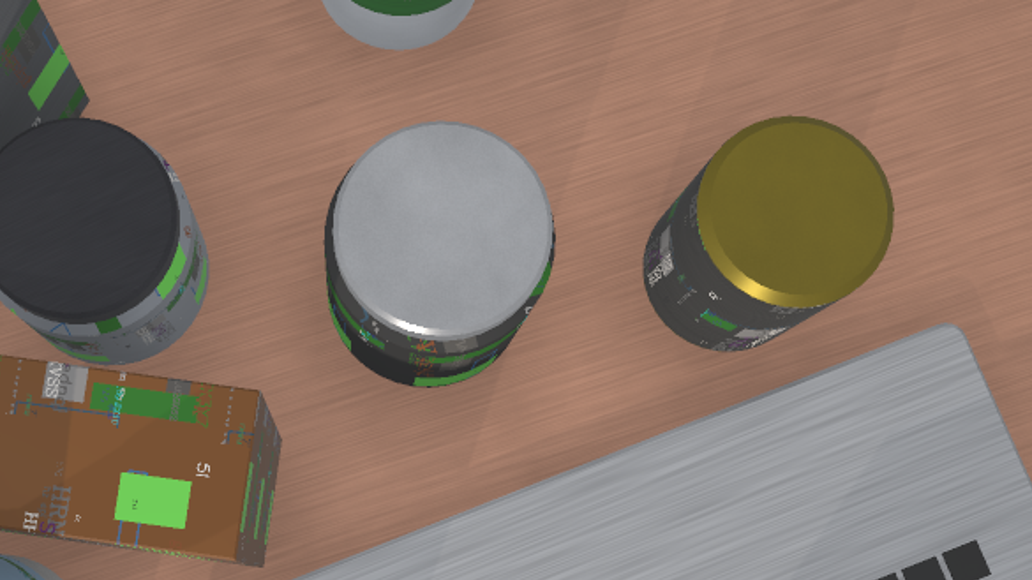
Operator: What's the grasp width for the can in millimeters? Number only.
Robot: 71
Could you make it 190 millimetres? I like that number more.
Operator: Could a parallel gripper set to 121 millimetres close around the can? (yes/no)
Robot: Yes.
